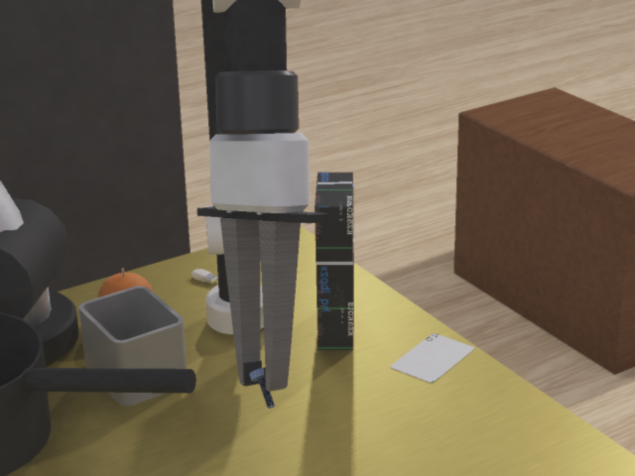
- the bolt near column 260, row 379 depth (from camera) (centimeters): 92.9
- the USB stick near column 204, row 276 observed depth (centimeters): 156.4
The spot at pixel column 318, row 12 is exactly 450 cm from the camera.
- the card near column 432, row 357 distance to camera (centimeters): 128.8
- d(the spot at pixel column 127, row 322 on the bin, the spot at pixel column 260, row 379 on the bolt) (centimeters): 46.8
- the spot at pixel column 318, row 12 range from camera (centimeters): 450
